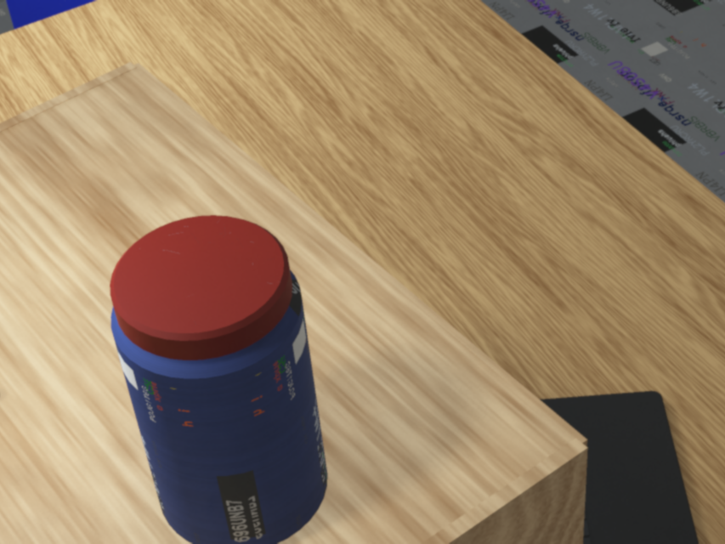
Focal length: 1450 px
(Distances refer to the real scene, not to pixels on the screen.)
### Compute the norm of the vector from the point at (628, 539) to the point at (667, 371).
226 mm

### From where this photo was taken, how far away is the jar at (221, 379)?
563 mm

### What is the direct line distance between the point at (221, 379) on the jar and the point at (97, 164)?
329 mm

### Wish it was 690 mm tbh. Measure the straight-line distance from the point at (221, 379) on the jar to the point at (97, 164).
329 mm

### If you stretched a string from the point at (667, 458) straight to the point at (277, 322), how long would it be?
907 mm

